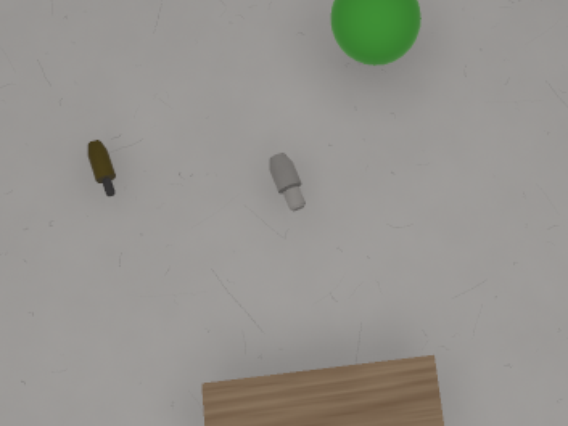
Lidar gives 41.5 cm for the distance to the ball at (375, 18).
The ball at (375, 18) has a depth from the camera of 41.5 cm.
